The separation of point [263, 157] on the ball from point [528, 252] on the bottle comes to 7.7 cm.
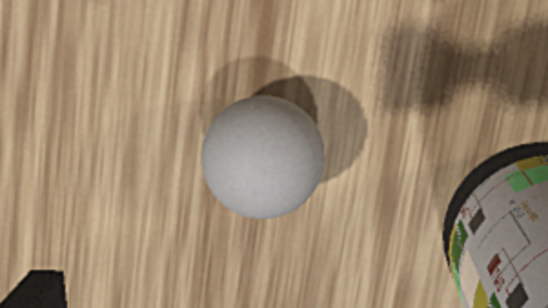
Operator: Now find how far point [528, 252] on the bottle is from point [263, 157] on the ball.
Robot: 7.7 cm
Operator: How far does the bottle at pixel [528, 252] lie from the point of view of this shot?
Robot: 19.7 cm
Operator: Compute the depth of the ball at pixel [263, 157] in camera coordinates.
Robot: 22.5 cm
